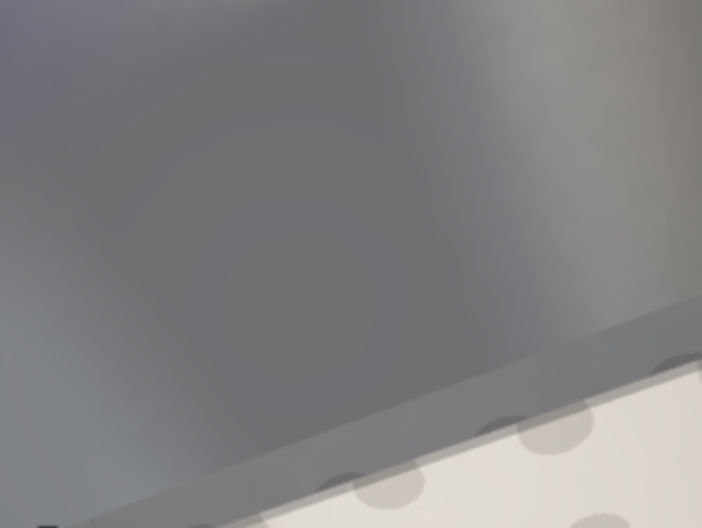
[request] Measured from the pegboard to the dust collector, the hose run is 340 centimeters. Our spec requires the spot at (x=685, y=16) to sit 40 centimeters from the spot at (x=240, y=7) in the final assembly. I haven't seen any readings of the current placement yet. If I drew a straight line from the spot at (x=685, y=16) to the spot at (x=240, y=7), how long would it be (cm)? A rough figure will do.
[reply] 47 centimeters.
